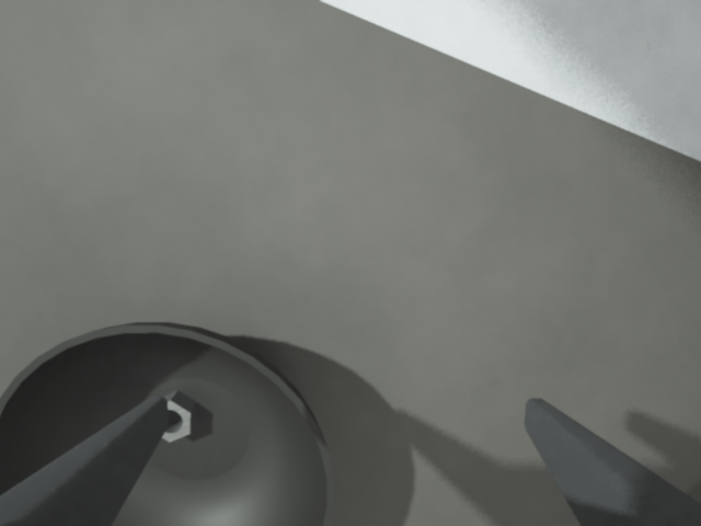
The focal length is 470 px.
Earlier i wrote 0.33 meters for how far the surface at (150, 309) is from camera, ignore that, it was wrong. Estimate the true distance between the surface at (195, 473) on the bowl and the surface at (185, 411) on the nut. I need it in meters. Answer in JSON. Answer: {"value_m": 0.043}
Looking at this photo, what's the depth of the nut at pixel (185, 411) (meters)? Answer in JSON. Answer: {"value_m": 0.222}
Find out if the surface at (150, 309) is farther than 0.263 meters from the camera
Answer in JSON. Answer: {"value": false}
